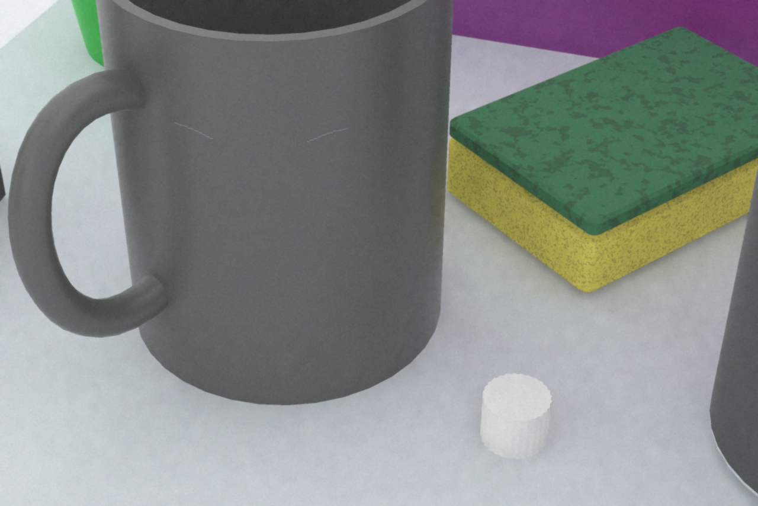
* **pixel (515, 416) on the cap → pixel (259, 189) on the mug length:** 86 mm
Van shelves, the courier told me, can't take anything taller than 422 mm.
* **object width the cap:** 17 mm
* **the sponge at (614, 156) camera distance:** 425 mm
